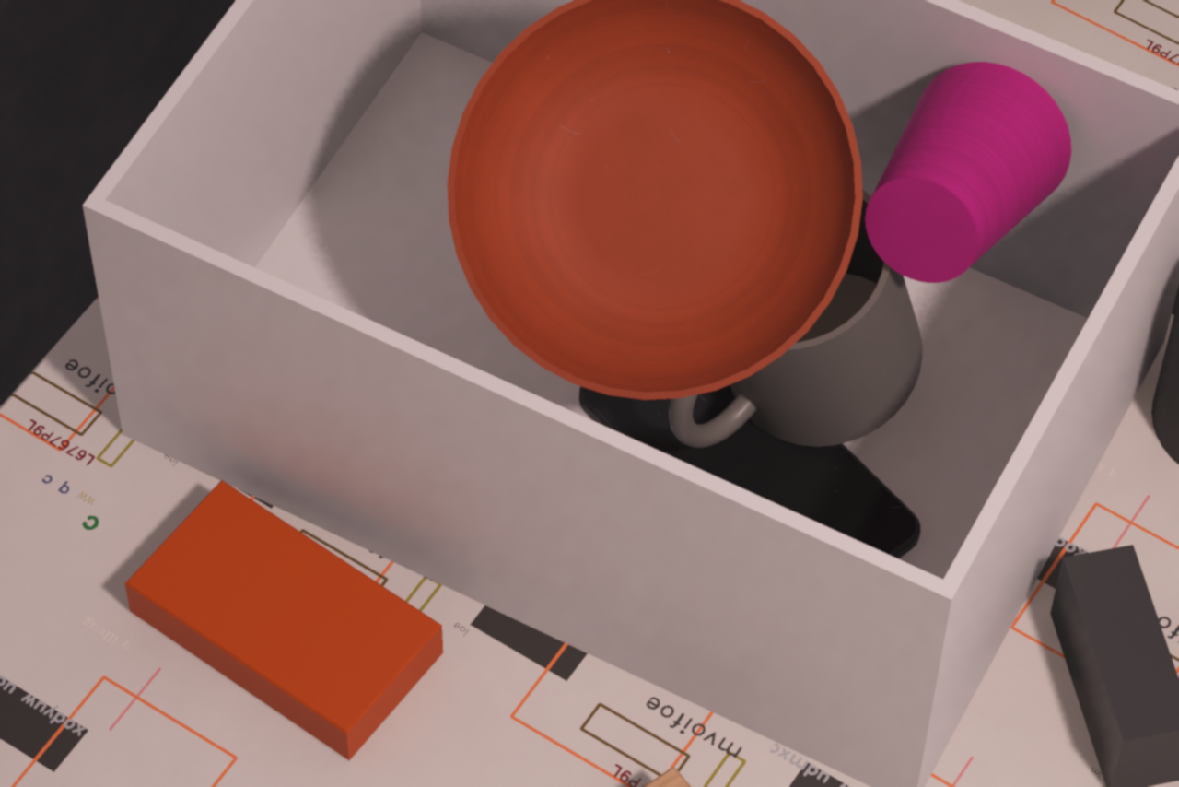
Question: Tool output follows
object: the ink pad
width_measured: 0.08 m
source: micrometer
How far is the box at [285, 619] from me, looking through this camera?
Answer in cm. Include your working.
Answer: Actual size ~ 6.8 cm
Endpoints: (238, 685), (329, 551)
Size in the image = sqrt((329 - 238)**2 + (685 - 551)**2) = 162 px
Focal length ~ 3760 px
Distance = focal length * actual size / size in the image = 3760 * 6.8 / 162 = 157.8 cm
